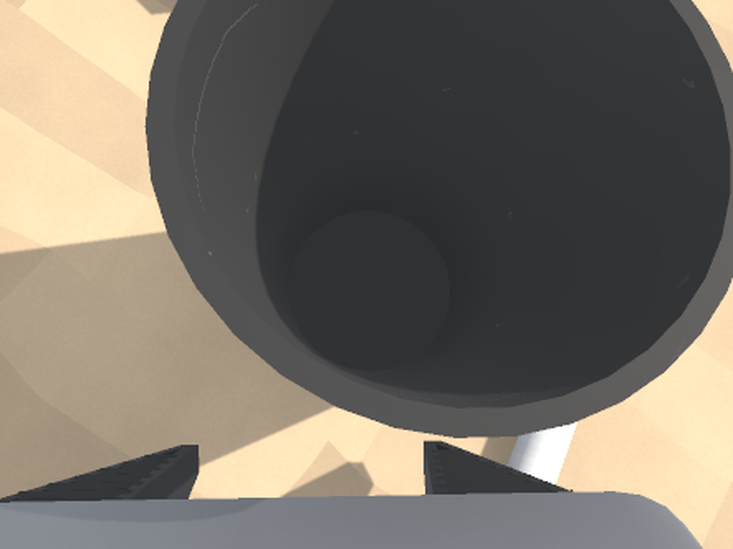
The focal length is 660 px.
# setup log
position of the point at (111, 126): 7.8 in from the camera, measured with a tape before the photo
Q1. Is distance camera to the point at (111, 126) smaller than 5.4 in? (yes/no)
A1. No

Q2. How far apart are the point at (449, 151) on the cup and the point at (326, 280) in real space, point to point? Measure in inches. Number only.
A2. 2.3

